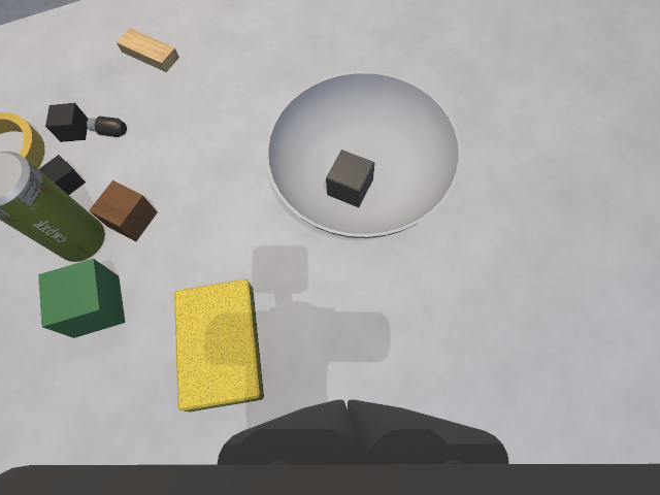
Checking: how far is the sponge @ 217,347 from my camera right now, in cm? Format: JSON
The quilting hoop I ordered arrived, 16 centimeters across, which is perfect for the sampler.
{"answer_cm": 41.9}

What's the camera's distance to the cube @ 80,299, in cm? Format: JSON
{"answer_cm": 41.3}

